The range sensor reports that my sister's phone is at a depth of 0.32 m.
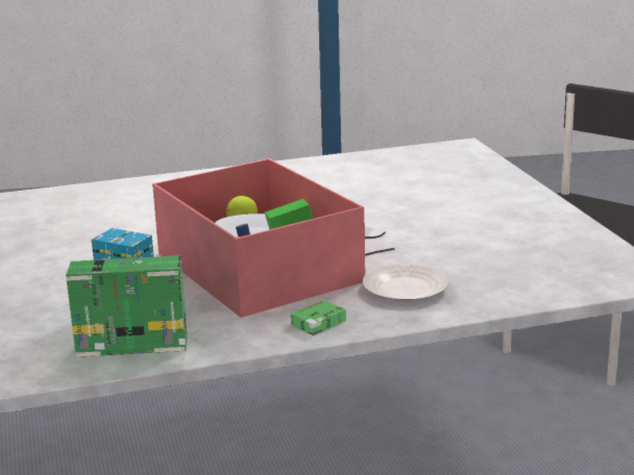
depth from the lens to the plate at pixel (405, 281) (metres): 2.32
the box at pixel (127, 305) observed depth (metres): 2.02
